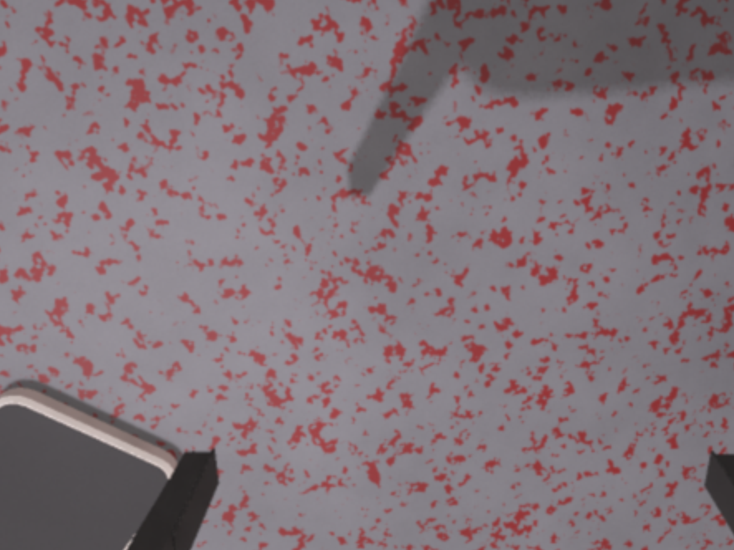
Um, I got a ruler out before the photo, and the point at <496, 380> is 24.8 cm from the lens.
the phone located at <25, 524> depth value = 25 cm
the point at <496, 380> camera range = 24.8 cm
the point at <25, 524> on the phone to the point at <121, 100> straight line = 16 cm
